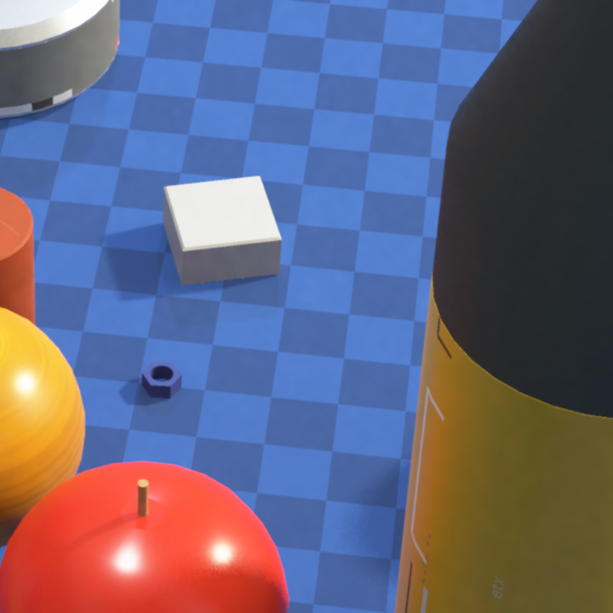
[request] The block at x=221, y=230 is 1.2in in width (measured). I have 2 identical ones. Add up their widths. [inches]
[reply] 2.4in
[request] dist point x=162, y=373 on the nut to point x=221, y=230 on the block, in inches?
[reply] About 2in
